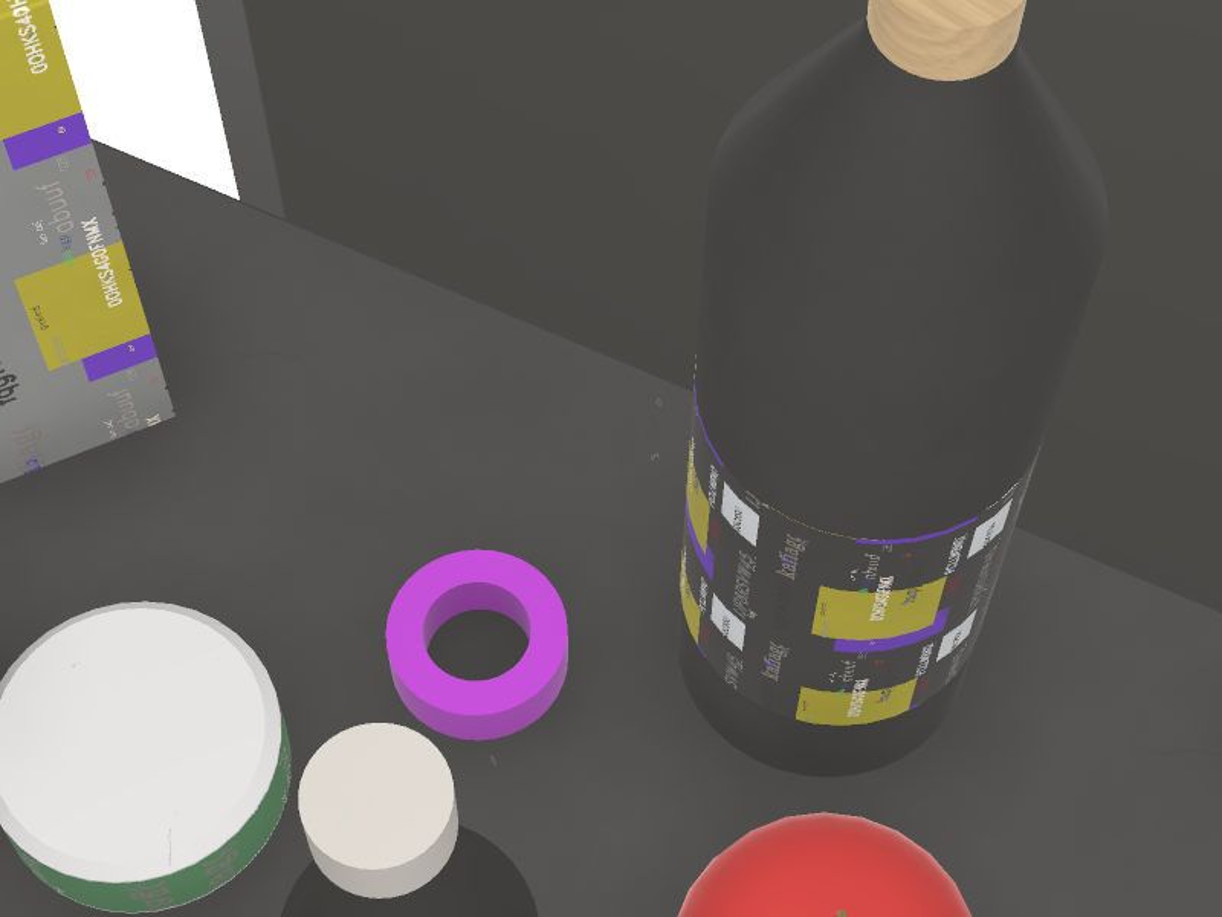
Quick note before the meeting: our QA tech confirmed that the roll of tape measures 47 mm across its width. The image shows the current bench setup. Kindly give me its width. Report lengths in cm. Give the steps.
Real size = 4.7 cm (your figure)
So the width is 4.7 cm.
